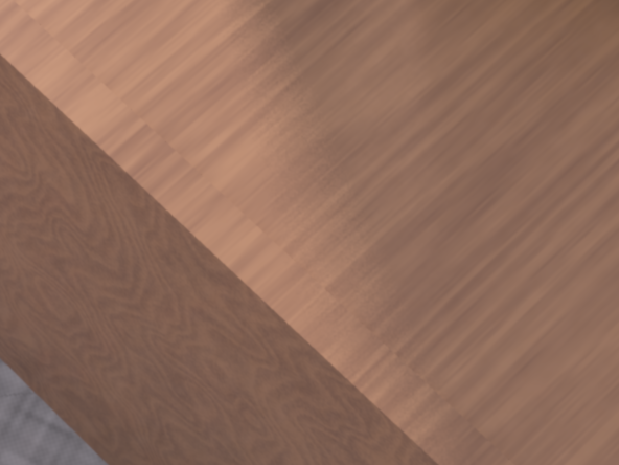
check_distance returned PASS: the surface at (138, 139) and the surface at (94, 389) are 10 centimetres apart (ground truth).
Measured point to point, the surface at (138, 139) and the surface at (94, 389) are 10 centimetres apart.
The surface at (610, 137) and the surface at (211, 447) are 9 centimetres apart.
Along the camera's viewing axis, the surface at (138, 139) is 38 centimetres out.
